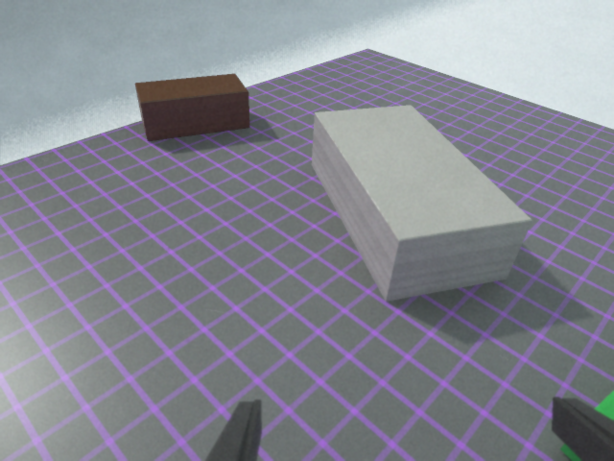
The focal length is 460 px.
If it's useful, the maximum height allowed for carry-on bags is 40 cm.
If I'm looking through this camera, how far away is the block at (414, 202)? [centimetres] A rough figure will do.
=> 19
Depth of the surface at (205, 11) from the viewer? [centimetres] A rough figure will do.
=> 54
